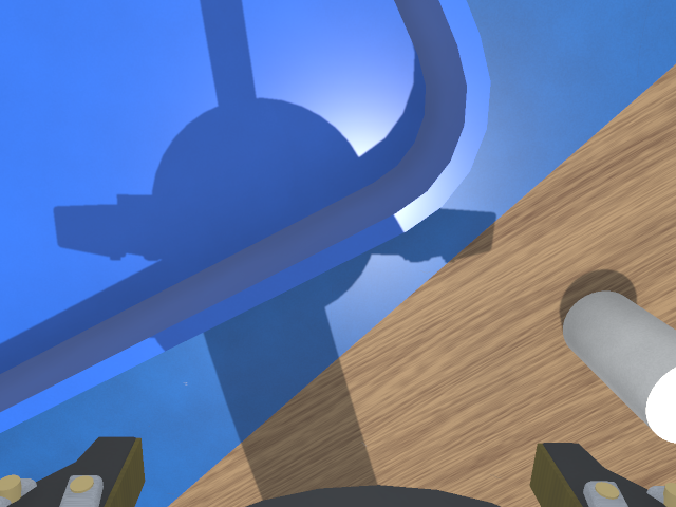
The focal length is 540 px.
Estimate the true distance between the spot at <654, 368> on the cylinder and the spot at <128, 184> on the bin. 21.9 cm
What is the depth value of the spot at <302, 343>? 25.8 cm
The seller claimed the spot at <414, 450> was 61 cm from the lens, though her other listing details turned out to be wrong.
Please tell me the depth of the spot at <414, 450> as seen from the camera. 28.1 cm
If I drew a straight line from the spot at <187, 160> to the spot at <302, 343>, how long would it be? 10.1 cm
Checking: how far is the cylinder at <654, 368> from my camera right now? 20.3 cm
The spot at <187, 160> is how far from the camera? 22.6 cm
